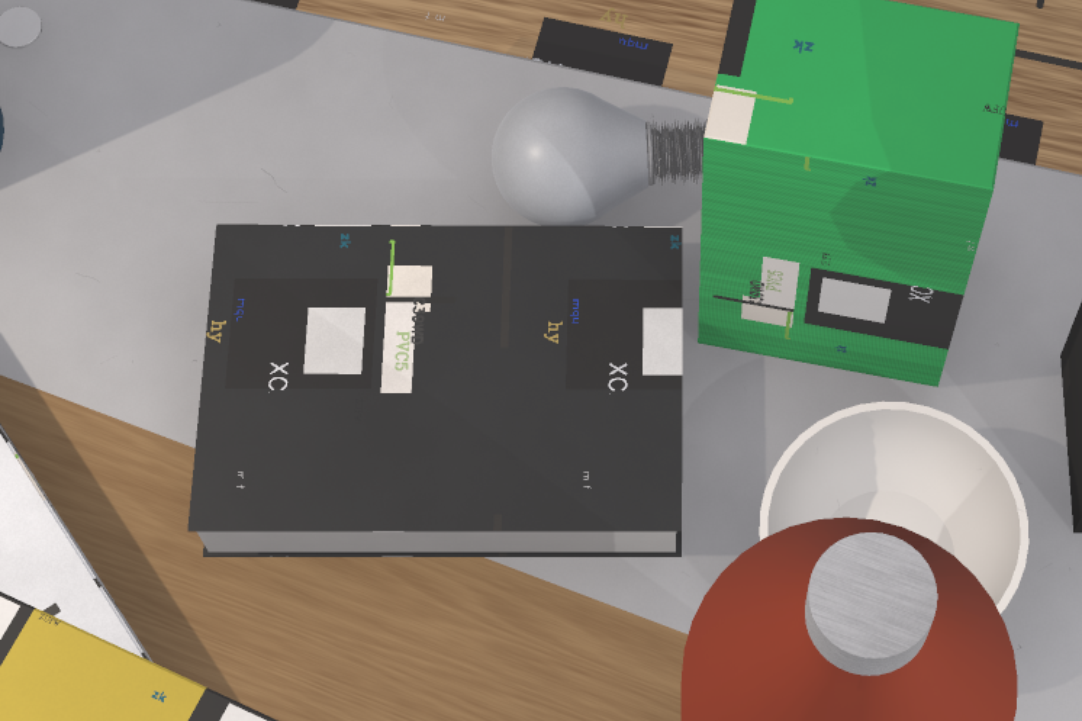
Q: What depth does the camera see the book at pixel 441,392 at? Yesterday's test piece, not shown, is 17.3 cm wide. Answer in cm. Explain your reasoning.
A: Physical span ≈ 12.3 cm
Edge pixels: (435, 225), (435, 556)
Apparent span = 556 - 225 = 331 px
Focal length ≈ 2390 px
Distance from the camera = focal length · physical span / apparent span = 2390 · 12.3 / 331 = 88.8 cm
